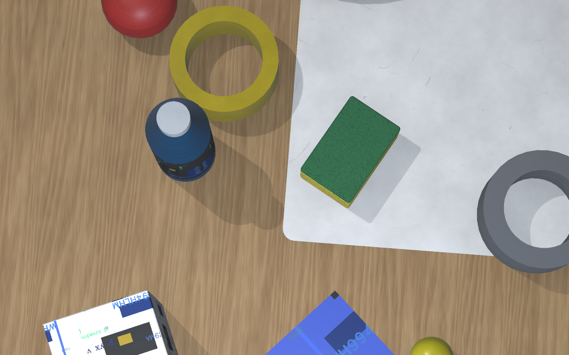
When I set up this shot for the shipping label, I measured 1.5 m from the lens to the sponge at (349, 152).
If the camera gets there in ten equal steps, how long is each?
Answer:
0.15 m
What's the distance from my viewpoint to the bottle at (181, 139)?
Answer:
about 1.39 m
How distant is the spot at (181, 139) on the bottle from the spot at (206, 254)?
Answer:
about 0.18 m
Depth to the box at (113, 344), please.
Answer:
about 1.34 m
